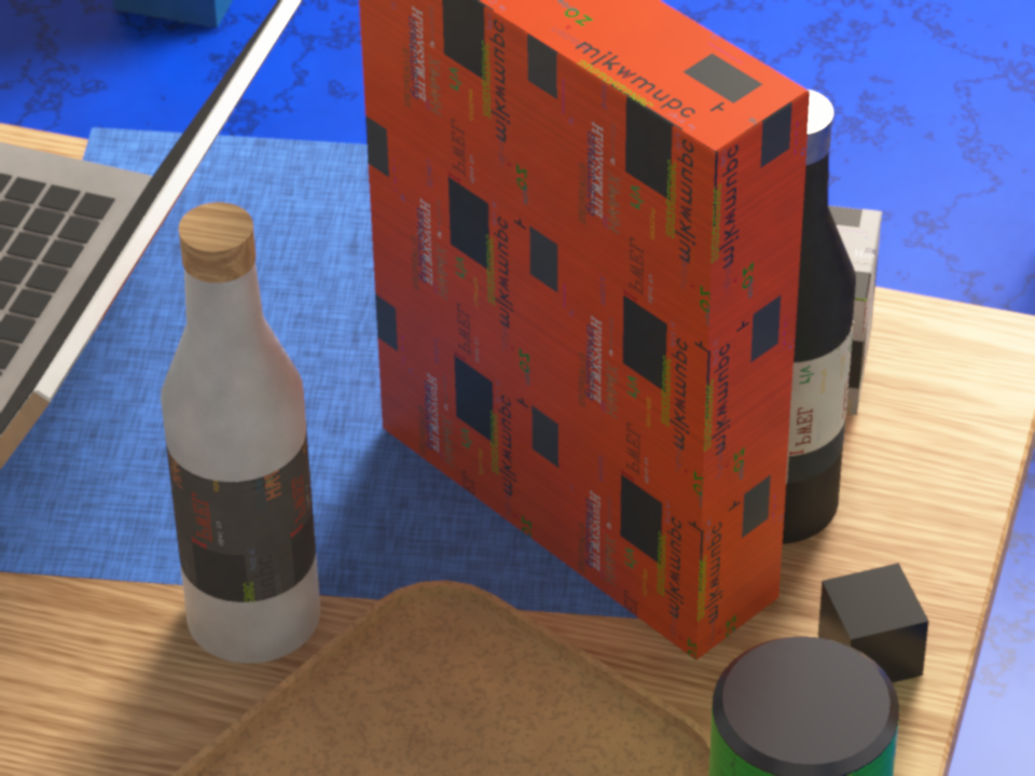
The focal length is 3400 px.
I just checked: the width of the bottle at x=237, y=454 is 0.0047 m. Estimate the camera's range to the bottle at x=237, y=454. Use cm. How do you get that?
0.0047 m can't be right, so I'll go by the picture.
Actual size ≈ 5.9 cm
Endpoints: (165, 438), (305, 426)
Size in the image = √((305 - 165)² + (438 - 426)²) = 141 px
Distance = focal length · actual size / size in the image = 3400 · 5.9 / 141 = 142.3 cm
